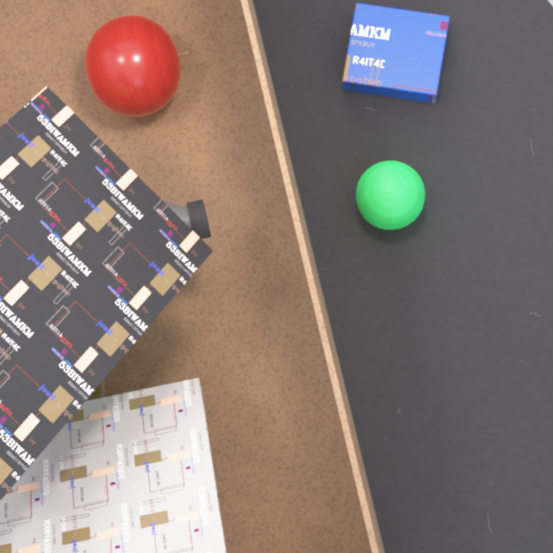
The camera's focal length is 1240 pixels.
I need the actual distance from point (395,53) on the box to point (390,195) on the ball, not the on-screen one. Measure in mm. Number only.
131

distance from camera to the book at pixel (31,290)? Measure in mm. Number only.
828

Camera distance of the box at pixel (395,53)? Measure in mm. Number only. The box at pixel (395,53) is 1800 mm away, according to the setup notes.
1800

